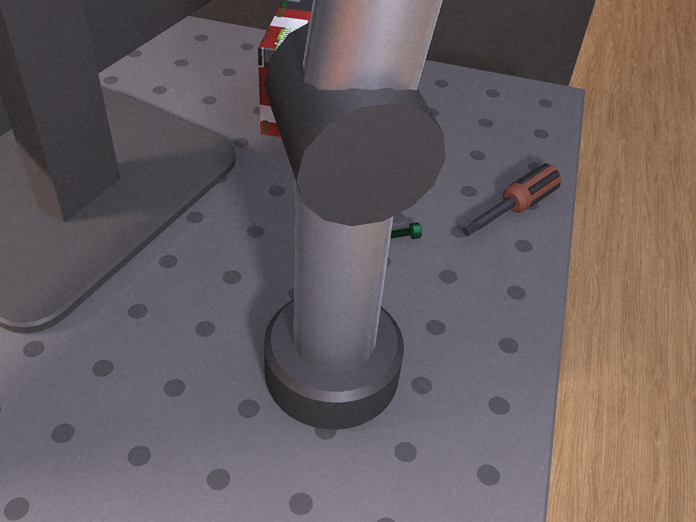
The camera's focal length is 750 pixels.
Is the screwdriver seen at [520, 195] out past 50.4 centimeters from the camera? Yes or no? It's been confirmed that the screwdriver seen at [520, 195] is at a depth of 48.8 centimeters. No.
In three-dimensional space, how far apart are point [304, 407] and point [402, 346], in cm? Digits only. 5.9
